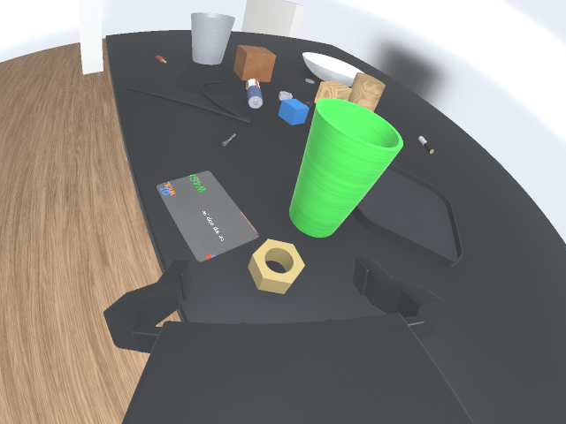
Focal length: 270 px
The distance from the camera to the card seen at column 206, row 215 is 8 inches.
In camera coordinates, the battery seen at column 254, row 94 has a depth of 14 inches.
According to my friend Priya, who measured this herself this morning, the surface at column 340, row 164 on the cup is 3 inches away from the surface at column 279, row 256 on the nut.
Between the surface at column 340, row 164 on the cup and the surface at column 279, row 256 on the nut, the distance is 3 inches.
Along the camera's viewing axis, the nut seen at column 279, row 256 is 7 inches out.
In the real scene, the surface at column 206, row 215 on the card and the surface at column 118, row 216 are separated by 42 inches, point to point.
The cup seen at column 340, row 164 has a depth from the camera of 6 inches.
